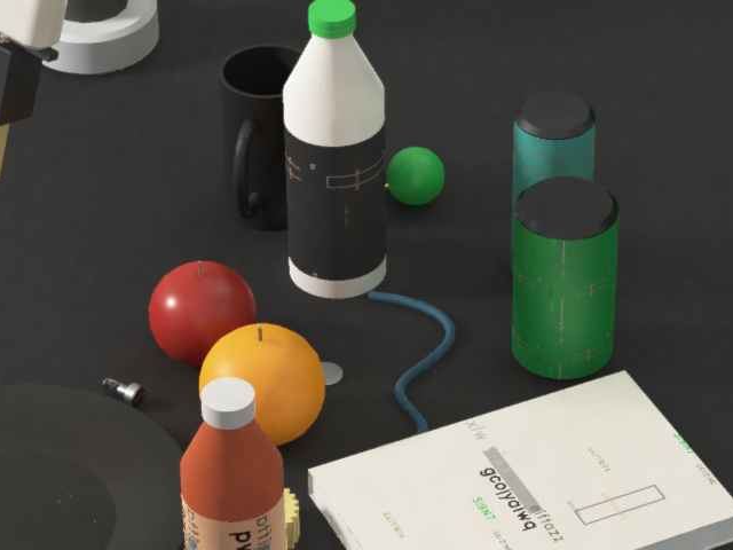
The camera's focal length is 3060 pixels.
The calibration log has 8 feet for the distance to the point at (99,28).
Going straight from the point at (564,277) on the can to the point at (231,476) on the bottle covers 1 foot.
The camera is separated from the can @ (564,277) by 7 feet.
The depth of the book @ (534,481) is 7 feet.
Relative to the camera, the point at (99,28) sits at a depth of 8 feet.
